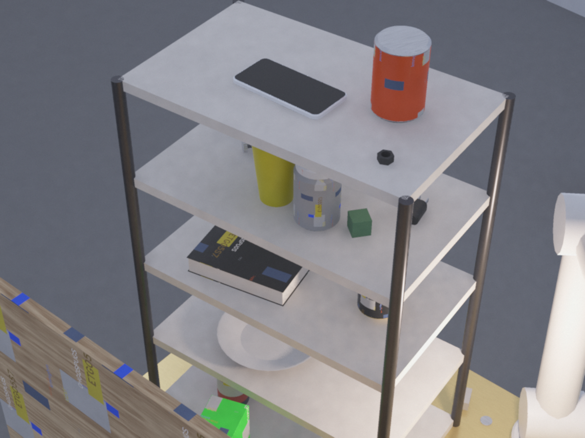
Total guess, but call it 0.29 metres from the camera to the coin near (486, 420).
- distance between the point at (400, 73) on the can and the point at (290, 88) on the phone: 0.17 metres
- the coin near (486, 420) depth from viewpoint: 1.91 metres
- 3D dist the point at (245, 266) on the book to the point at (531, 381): 1.58 metres
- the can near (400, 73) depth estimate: 1.34 metres
